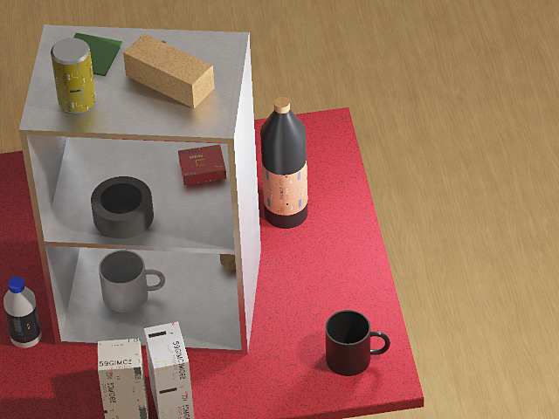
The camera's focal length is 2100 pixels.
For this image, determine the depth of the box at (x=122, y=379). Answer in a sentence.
The z-distance from the camera to the box at (x=122, y=379) is 3.74 m.
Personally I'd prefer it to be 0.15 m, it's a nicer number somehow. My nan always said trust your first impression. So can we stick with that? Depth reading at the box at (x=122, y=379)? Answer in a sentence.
The range from the camera to the box at (x=122, y=379) is 3.74 m.
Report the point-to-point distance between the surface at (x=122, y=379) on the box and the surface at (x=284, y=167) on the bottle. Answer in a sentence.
The 3D distance between the surface at (x=122, y=379) on the box and the surface at (x=284, y=167) on the bottle comes to 0.58 m.
